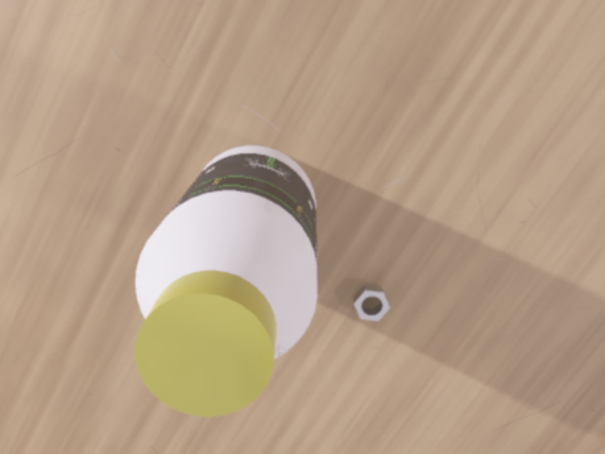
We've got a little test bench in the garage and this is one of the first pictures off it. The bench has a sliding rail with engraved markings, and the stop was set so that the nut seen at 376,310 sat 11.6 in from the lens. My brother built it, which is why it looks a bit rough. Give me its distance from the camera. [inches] 11.6
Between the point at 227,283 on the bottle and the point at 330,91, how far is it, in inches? 5.4
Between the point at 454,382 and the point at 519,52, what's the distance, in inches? 6.4
